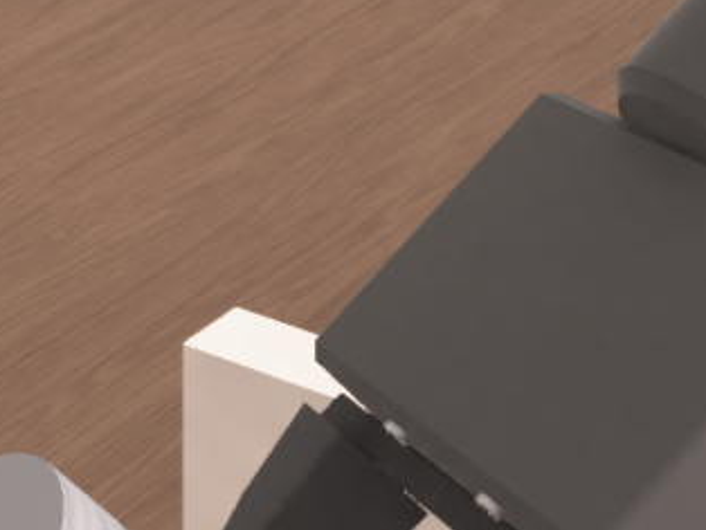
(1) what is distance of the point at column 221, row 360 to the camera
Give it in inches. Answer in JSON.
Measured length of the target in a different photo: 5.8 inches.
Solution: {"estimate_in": 21.4}
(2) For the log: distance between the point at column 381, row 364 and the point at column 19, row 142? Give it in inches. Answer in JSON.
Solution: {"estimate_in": 92.3}
